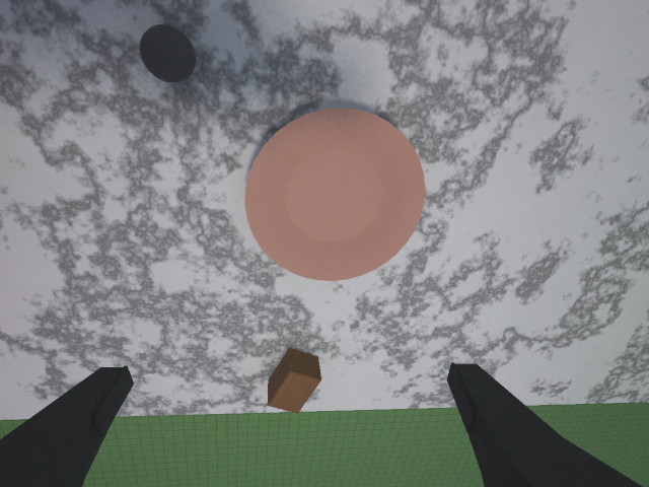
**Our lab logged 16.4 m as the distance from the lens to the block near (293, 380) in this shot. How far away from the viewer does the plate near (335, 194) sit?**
13.9 in

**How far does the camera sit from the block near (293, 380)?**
16.4 m can't be right. It looks like about 16.4 in.

